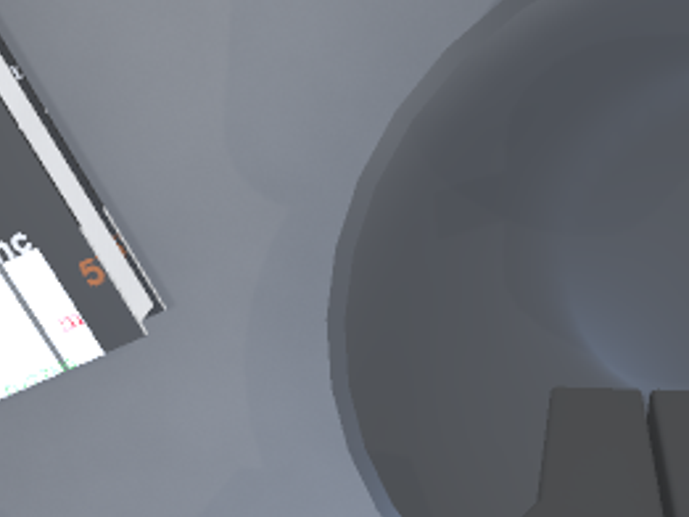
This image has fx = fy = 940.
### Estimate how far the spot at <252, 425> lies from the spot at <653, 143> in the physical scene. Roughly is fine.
11 cm

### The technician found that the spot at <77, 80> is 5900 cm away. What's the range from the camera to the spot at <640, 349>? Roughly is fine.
19 cm

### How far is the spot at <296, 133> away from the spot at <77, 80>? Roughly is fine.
4 cm

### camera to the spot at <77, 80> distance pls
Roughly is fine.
I think there's been a mix-up: it looks like 19 cm, not 5900 cm.

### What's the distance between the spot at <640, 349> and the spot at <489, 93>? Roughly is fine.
7 cm

